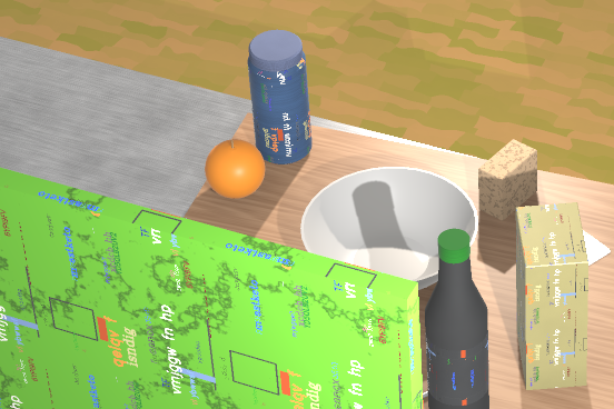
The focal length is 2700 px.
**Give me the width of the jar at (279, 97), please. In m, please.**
0.06 meters

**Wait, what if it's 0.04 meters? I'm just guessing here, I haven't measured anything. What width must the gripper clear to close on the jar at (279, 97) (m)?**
0.06 meters

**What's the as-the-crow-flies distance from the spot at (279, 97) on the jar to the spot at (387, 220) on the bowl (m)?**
0.18 meters

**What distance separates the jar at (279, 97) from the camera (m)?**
2.89 meters

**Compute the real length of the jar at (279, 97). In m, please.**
0.15 meters

